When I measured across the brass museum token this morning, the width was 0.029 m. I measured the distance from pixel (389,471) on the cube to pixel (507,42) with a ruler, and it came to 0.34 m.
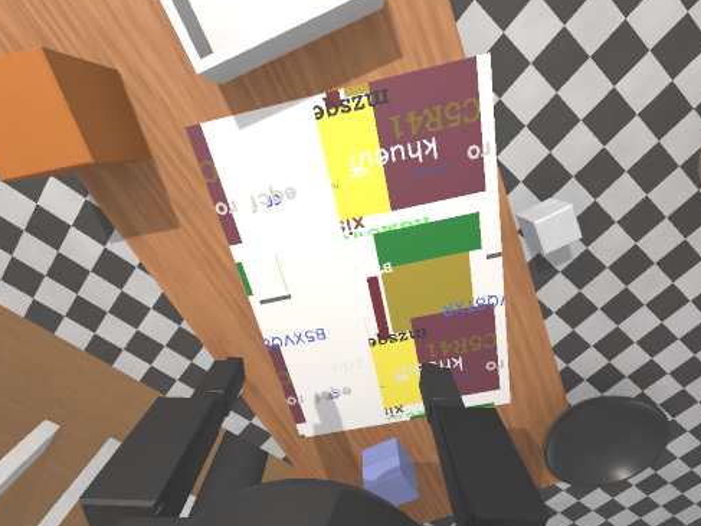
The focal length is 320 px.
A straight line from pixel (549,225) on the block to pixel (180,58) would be 0.26 m long.
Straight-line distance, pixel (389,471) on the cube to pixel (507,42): 0.34 m.
